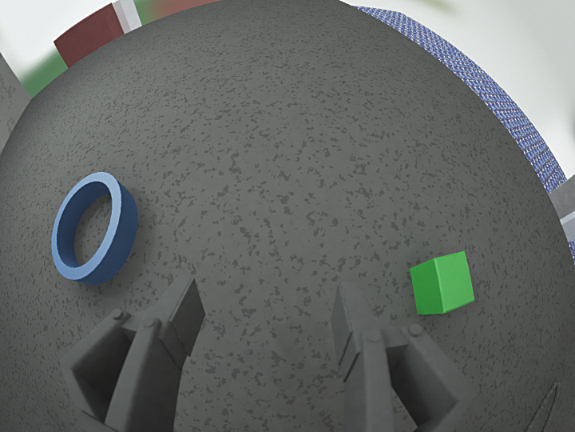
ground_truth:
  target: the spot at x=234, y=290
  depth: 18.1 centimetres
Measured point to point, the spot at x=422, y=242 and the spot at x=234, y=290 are 18.5 centimetres apart.
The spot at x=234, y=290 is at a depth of 18.1 centimetres.
